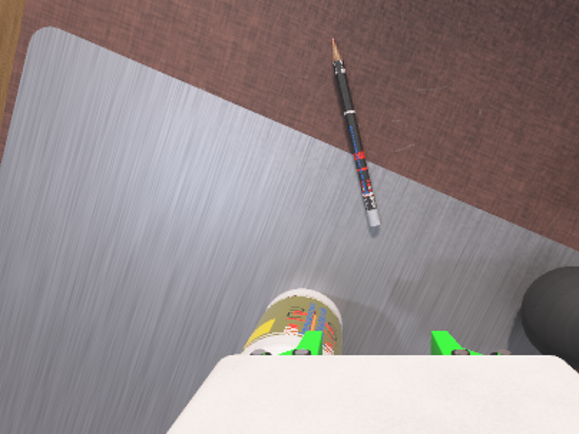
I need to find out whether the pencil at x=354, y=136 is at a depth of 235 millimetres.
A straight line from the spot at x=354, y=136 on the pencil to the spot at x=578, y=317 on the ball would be 177 millimetres long.
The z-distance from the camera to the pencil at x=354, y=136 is 261 millimetres.
